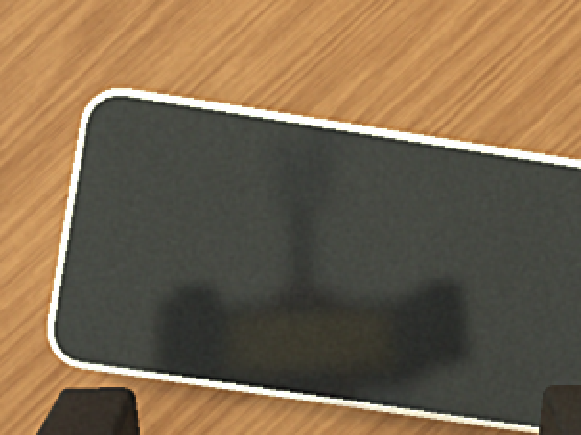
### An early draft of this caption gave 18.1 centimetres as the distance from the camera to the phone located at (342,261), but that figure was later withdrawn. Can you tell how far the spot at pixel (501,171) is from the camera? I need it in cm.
18.5 centimetres

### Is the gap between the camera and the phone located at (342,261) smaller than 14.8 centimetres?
No

